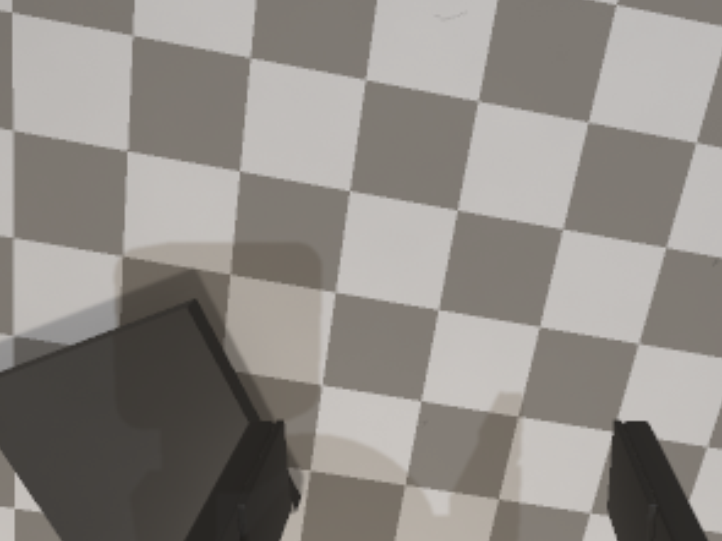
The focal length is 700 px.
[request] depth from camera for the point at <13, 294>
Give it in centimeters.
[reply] 25.1 centimetres
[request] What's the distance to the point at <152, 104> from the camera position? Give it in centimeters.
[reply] 22.5 centimetres
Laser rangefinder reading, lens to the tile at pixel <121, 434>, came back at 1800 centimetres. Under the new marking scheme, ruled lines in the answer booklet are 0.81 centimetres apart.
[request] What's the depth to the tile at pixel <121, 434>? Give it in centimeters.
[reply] That 1800 centimetres doesn't fit this picture. I'd estimate 25.3 centimetres.
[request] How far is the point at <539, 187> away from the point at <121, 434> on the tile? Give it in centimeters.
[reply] 16.3 centimetres
